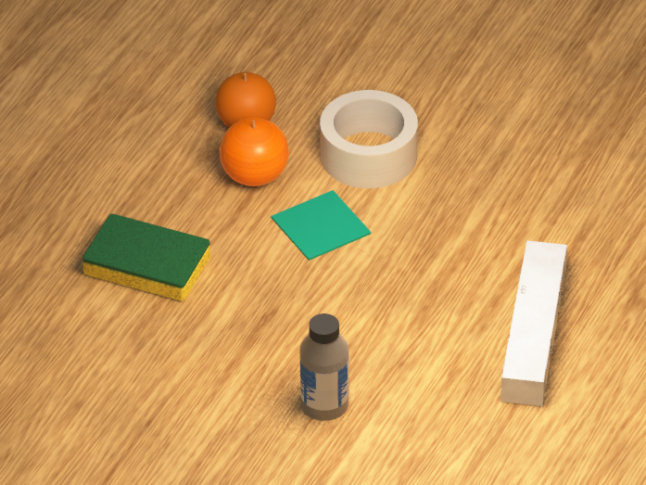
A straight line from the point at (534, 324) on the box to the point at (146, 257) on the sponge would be 0.41 m long.
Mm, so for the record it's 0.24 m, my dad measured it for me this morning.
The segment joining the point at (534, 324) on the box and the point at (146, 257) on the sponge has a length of 0.24 m.
